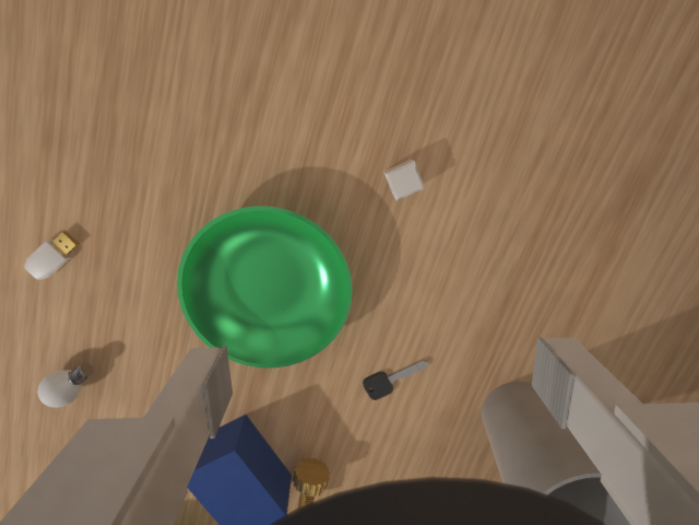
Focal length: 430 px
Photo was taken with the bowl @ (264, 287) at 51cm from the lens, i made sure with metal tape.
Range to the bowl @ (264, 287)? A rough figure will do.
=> 51cm
